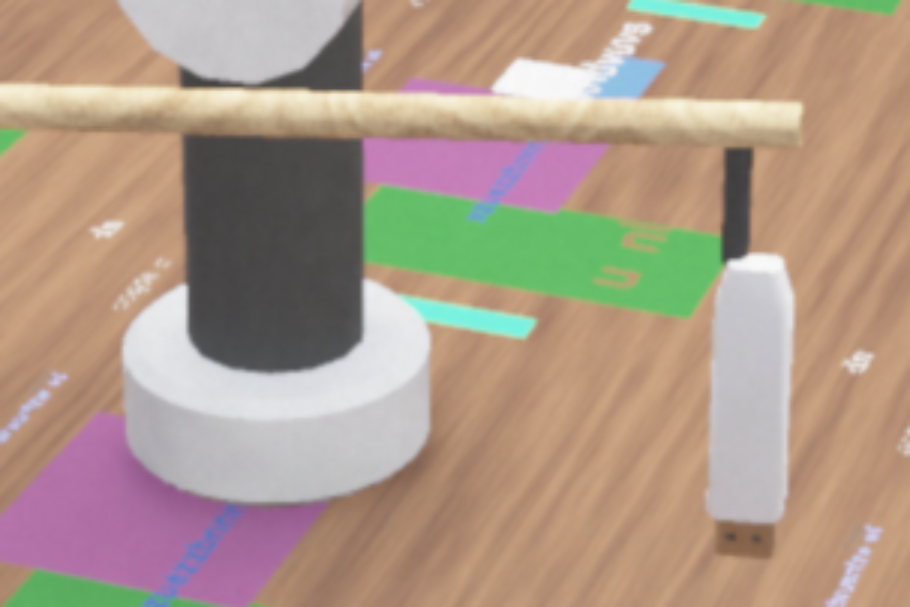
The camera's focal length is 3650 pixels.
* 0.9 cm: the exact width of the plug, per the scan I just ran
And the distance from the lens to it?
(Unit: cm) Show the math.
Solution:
Physical span: about 0.9 cm (from the question)
Endpoints: (714, 405), (789, 408)
Apparent span = sqrt((789 - 714)^2 + (408 - 405)^2) = 75 px
Distance = focal length * physical span / apparent span = 3650 * 0.9 / 75 = 43.8 cm
